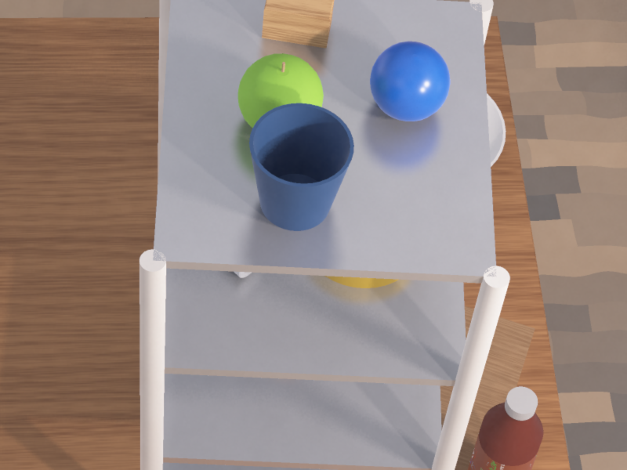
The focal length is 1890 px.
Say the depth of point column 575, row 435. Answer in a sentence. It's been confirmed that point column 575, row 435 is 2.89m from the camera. Point column 575, row 435 has a depth from the camera of 2.89m.
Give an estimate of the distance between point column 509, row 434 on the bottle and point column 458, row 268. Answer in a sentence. The straight-line distance between point column 509, row 434 on the bottle and point column 458, row 268 is 0.39m.
